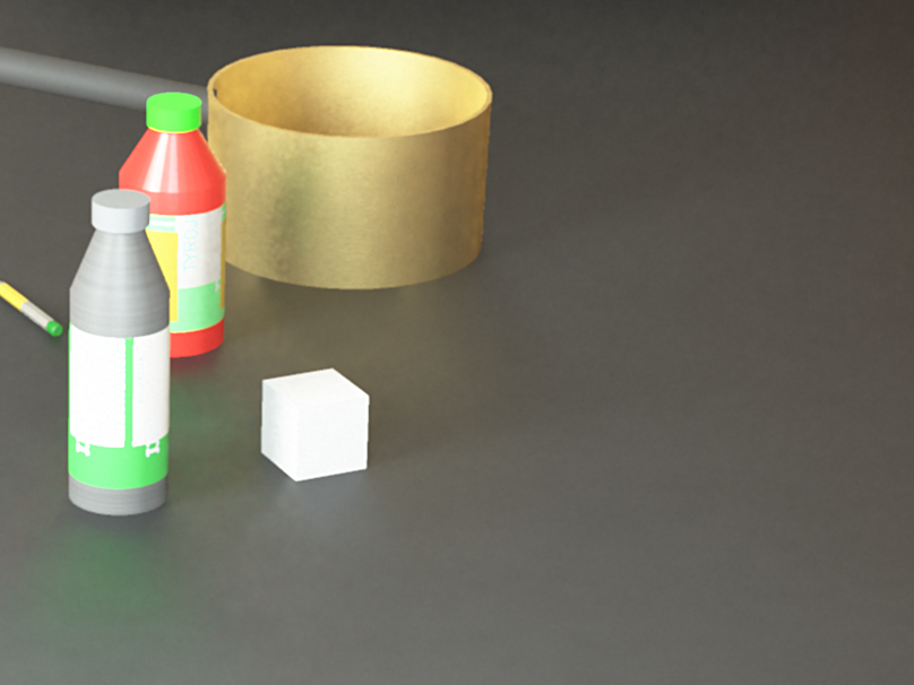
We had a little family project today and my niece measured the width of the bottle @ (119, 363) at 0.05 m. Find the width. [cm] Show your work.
Real span ≈ 5.0 cm (given)
No estimate is needed, so the answer is 5.0 cm.
